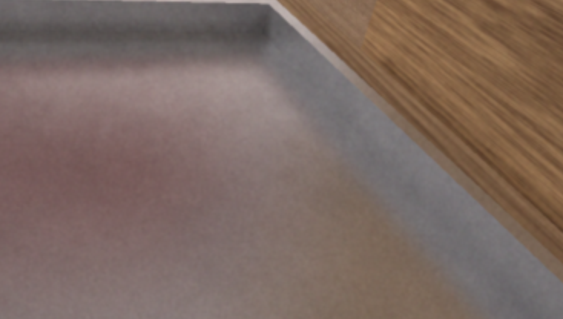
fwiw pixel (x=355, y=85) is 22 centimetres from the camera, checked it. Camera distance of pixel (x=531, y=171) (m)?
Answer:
0.286
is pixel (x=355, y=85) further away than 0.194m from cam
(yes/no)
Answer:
Yes
